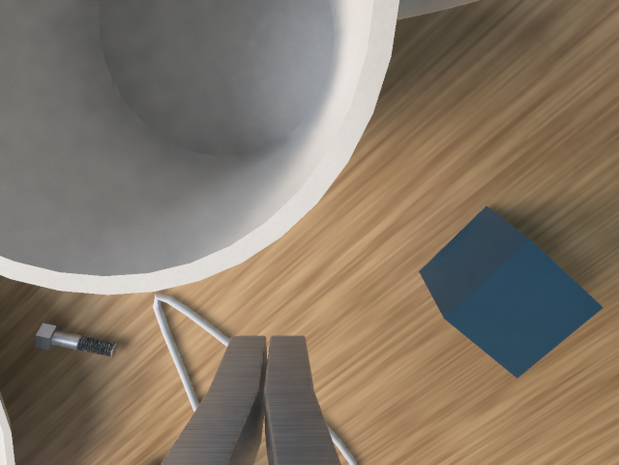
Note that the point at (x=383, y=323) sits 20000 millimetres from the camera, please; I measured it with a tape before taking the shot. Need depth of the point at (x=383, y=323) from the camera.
It looks closer to 181 millimetres, so I'd double-check that 20000 millimetres.
